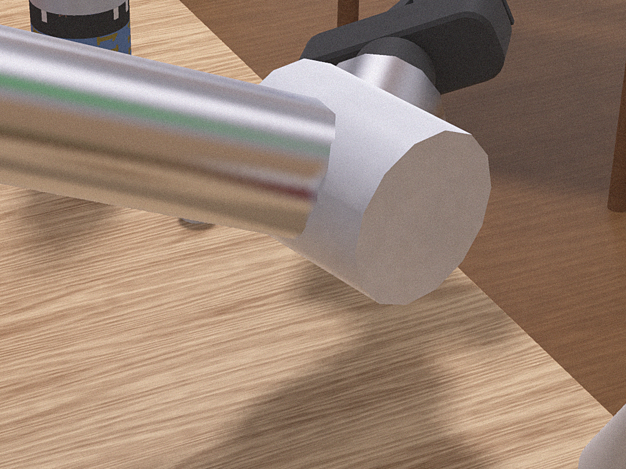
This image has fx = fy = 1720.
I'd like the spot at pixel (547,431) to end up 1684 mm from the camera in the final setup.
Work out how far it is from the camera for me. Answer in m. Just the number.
0.869
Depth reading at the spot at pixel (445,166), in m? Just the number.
0.805
